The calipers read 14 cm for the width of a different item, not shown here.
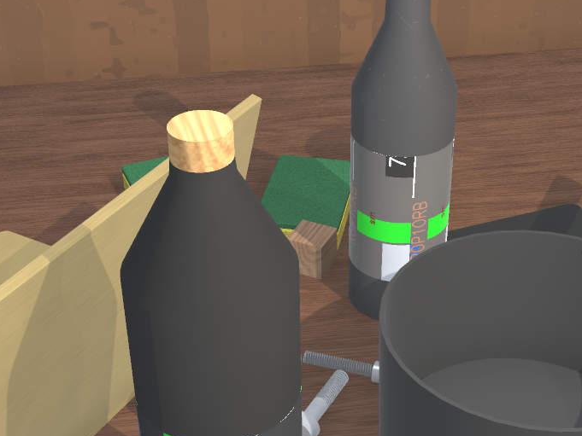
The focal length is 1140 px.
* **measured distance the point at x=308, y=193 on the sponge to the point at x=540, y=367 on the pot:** 27 cm
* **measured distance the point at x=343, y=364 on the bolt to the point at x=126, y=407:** 16 cm
